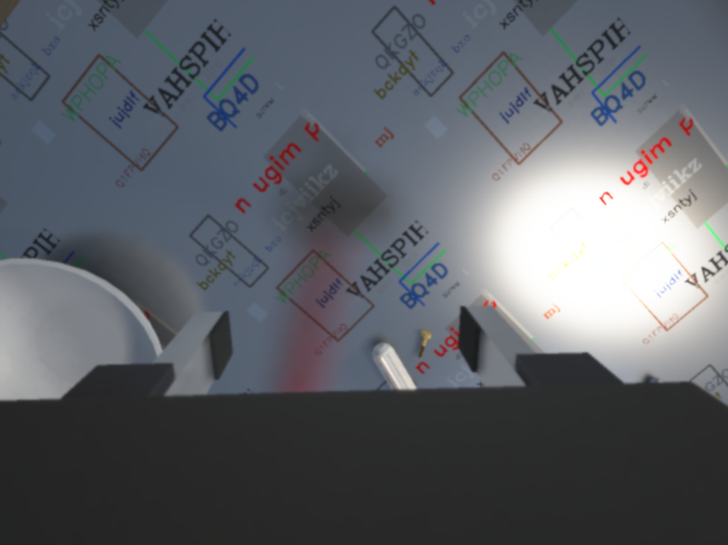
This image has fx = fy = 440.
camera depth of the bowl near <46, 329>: 29.8 cm
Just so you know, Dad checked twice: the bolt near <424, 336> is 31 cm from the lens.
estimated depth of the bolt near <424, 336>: 31 cm
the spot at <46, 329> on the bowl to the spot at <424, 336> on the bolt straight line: 26 cm
